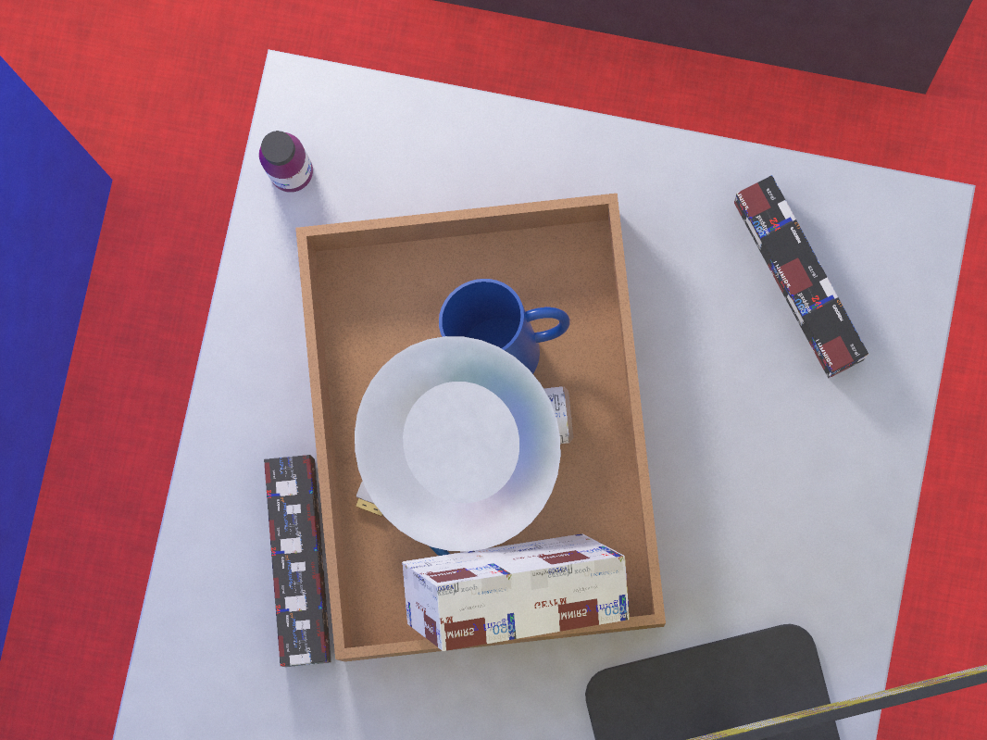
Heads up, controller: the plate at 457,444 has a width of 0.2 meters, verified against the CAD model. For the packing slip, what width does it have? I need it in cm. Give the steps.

Actual size = 20.0 cm (given)
No estimate is needed, so the answer is 20.0 cm.
